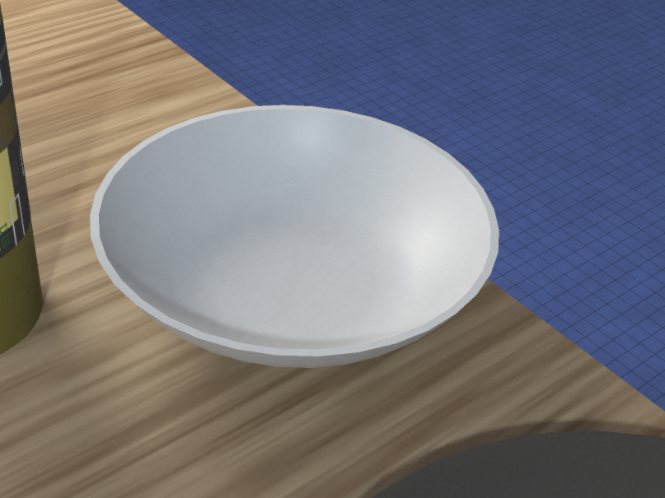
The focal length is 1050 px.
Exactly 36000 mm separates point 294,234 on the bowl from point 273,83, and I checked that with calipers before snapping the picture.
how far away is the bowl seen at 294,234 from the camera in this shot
That's 423 mm.
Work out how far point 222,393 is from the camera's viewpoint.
Looks like 360 mm.
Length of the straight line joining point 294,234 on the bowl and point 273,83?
36000 mm can't be right. It looks like about 1691 mm.
